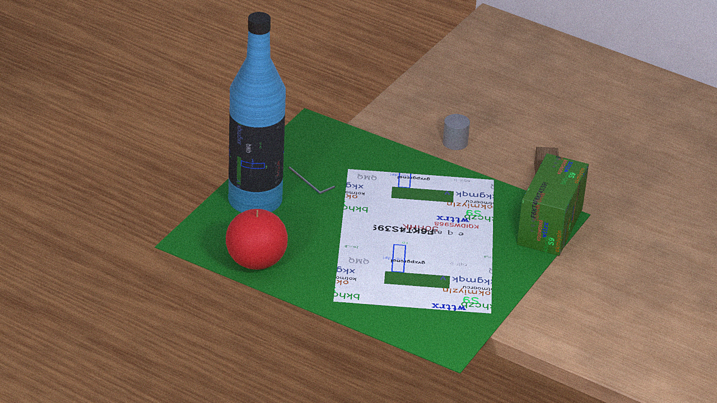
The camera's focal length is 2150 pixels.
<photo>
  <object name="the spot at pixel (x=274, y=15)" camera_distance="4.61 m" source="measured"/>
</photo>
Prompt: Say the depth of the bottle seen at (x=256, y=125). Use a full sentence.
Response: The z-distance from the camera to the bottle seen at (x=256, y=125) is 2.9 m.

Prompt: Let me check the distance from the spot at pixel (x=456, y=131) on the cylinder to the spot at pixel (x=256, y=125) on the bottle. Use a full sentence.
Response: Going straight from the spot at pixel (x=456, y=131) on the cylinder to the spot at pixel (x=256, y=125) on the bottle covers 0.36 m.

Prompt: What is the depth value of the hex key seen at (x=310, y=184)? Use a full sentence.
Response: The depth of the hex key seen at (x=310, y=184) is 3.05 m.

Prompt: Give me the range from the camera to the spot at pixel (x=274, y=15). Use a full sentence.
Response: Seen from the camera, the spot at pixel (x=274, y=15) lies at a depth of 4.61 m.

